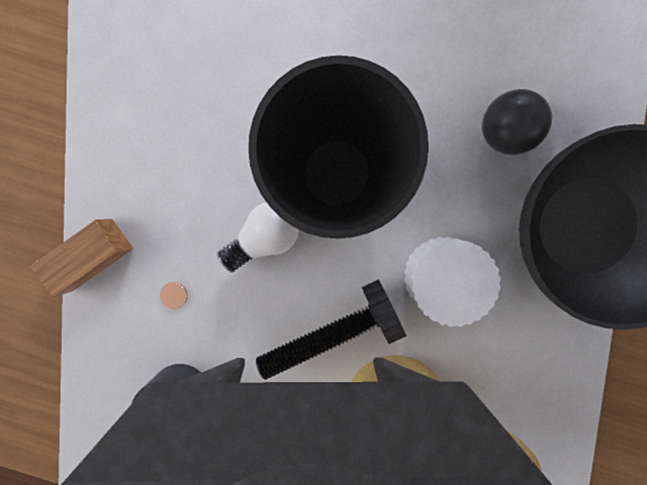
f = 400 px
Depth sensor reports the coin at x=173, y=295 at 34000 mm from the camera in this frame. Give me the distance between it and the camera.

34000 mm can't be right. It looks like about 266 mm.

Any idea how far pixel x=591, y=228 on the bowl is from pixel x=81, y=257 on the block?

Approx. 322 mm

